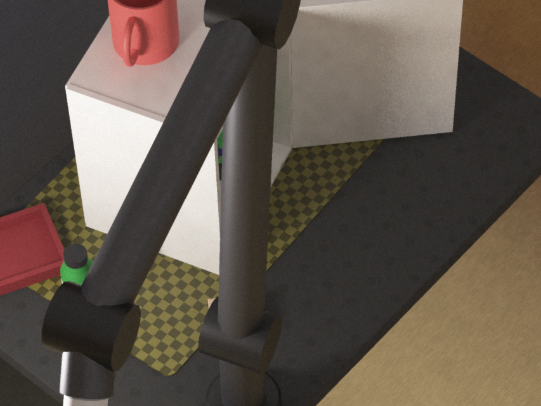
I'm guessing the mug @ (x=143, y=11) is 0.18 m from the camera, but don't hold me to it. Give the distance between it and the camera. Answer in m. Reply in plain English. I'd estimate 2.74 m.
